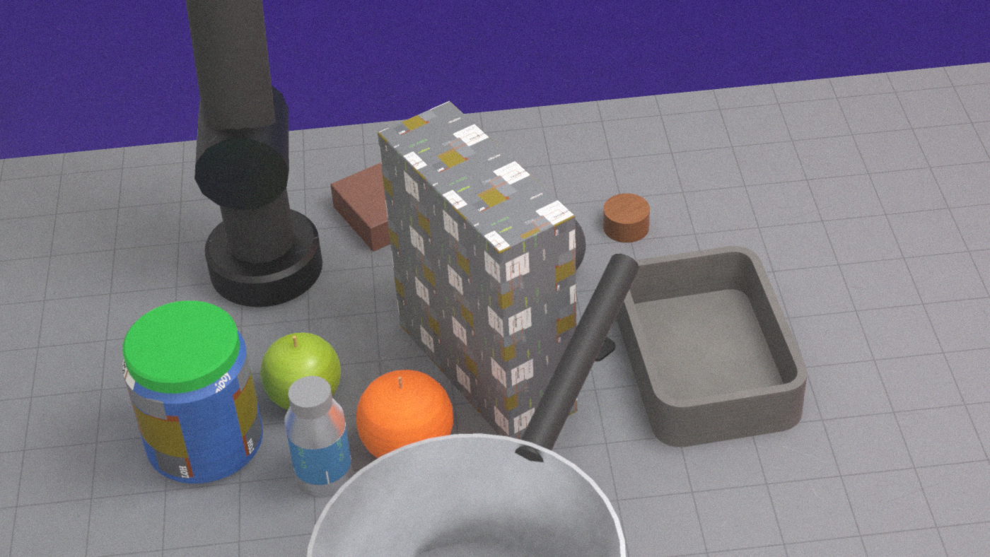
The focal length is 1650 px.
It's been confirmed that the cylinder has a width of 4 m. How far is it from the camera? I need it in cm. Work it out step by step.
4 m can't be right, so I'll go by the picture.
Actual size ≈ 3.9 cm
Endpoints: (603, 218), (649, 218)
Size in pixels = 649 - 603 = 46 px
Distance from the camera = focal length · actual size / size in pixels = 1650 · 3.9 / 46 = 139.9 cm
